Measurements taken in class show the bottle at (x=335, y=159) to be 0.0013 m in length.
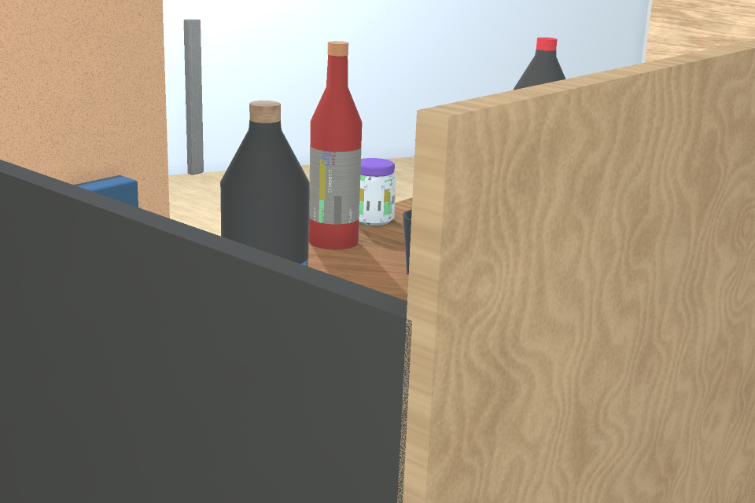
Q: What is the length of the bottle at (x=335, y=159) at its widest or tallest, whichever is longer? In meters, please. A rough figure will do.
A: Roughly 0.3 m. The 0.0013 m figure must have the wrong number or unit.
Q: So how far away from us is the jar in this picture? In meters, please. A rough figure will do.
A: 1.6 m
